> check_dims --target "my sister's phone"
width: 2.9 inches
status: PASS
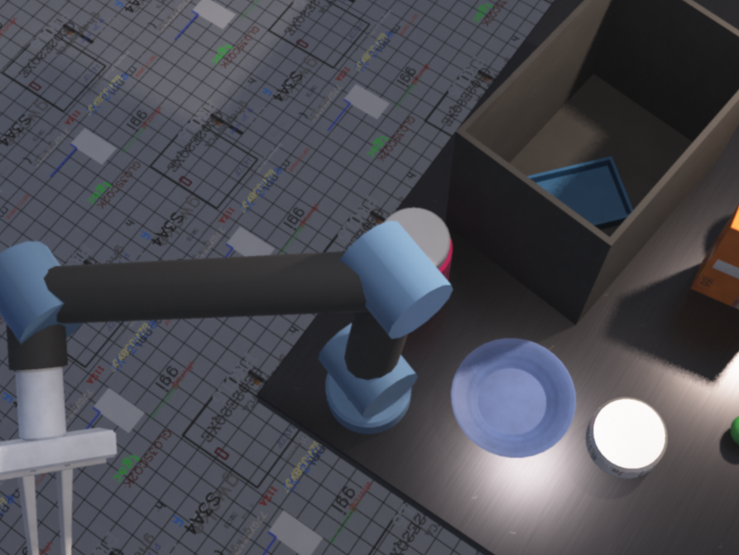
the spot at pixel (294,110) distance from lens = 87.6 inches
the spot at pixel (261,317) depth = 80.7 inches
